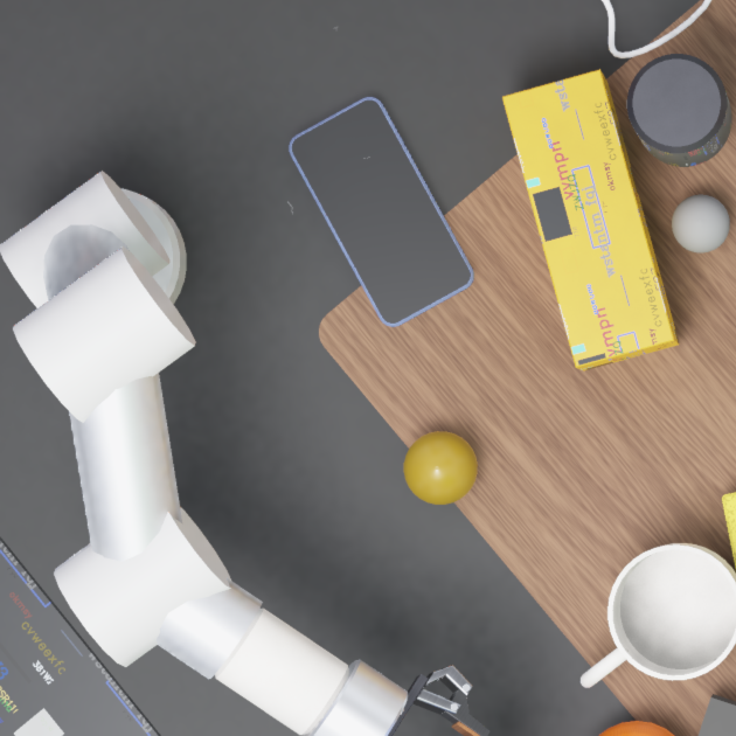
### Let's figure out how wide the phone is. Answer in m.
approximately 0.07 metres

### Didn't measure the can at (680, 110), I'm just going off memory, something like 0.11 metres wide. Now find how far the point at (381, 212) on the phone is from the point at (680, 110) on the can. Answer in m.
approximately 0.25 metres

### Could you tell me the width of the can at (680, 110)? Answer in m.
approximately 0.07 metres

